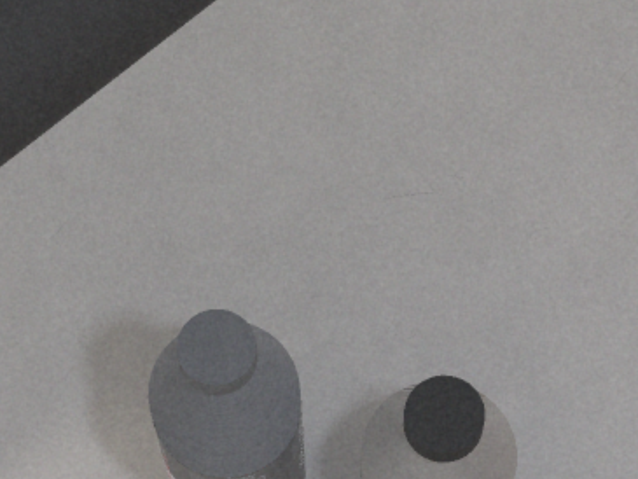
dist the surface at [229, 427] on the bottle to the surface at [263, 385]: 2 cm.
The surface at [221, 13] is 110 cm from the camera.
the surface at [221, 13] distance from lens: 110 cm.
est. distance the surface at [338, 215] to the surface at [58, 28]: 32 cm.
